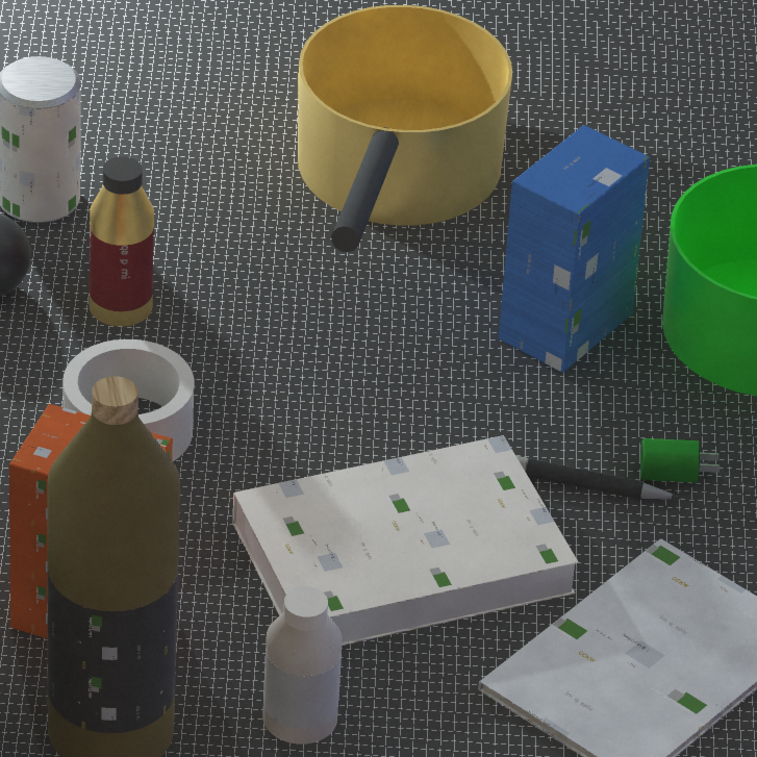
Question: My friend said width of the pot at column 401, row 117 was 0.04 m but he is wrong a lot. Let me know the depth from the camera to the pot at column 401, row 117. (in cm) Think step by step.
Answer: Real size: about 16.4 cm
Opposite edges: (298, 128), (505, 128)
Size in pixels = 505 - 298 = 207 px
Focal length: about 4380 px
Depth = focal length * real size / size in pixels = 4380 * 16.4 / 207 = 347.0 cm
